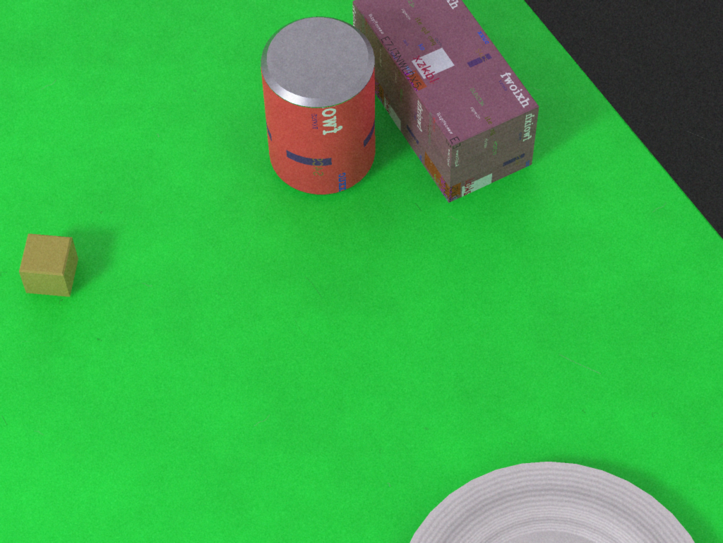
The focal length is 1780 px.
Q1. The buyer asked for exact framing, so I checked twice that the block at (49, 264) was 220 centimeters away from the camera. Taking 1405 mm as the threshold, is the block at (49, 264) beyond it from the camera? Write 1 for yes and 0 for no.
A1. 1

